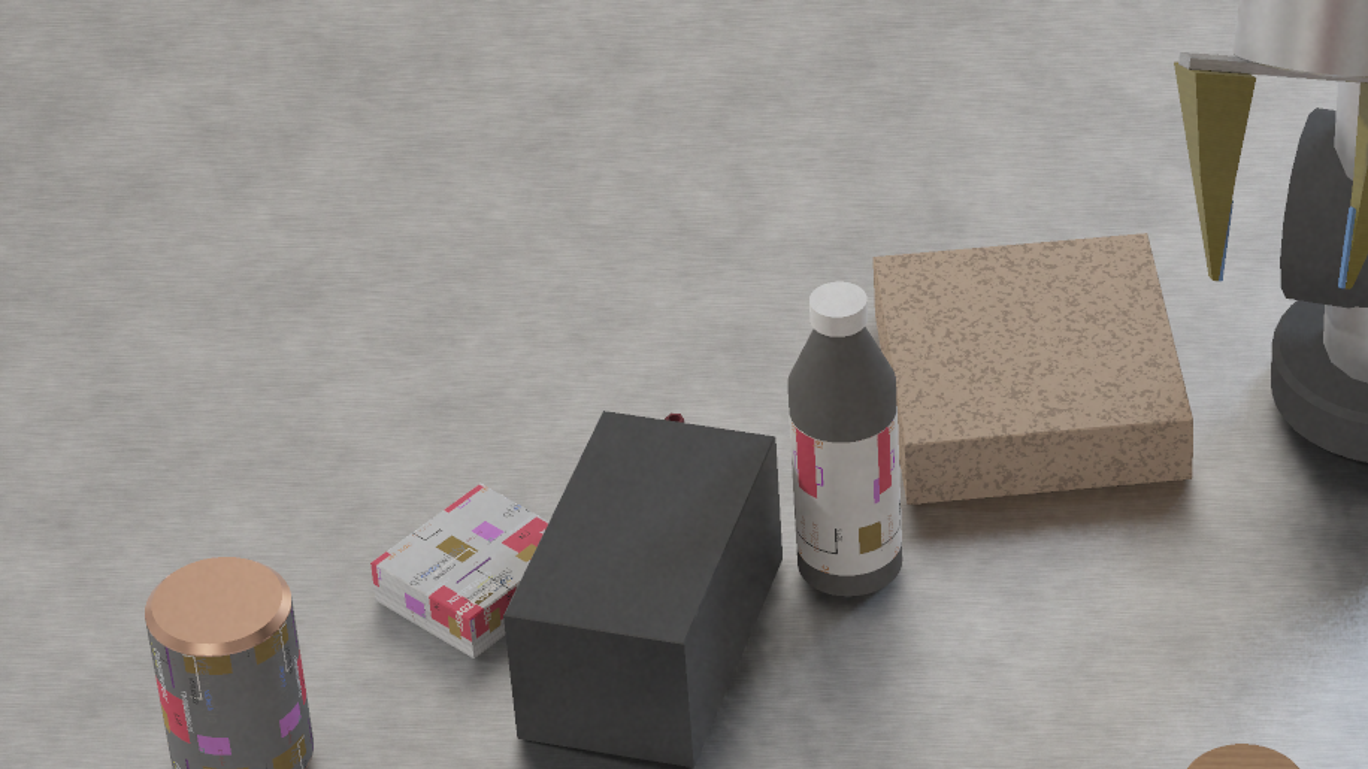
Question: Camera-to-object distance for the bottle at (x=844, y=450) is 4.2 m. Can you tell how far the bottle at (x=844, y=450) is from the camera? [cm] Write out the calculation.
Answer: Depth ≈ 420.0 cm (from the question)
No estimate is needed, so the answer is 420.0 cm.
